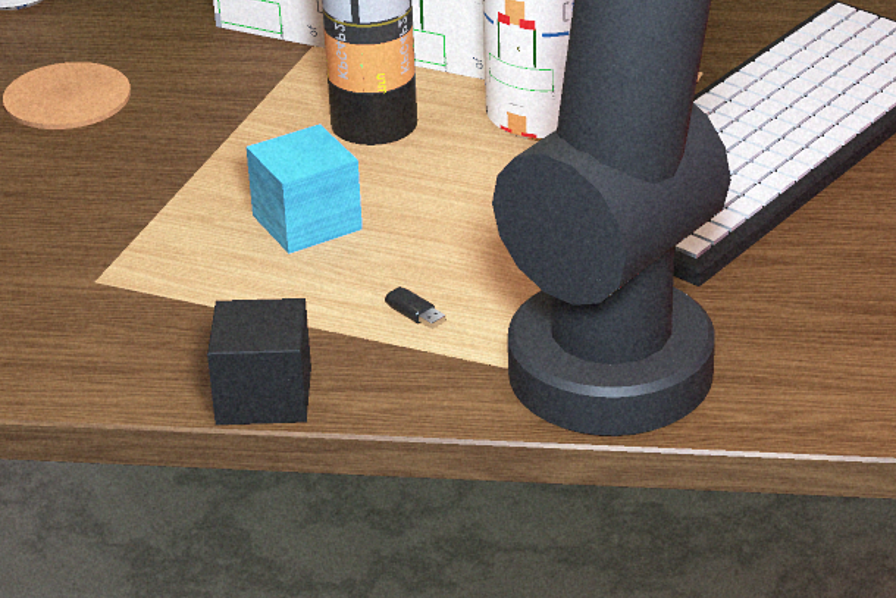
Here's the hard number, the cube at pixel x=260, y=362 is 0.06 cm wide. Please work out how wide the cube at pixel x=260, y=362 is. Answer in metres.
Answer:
About 0.06m, going by the photo. Is 0.06 cm a typo?
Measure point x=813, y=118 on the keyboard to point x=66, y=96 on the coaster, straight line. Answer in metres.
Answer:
0.52m
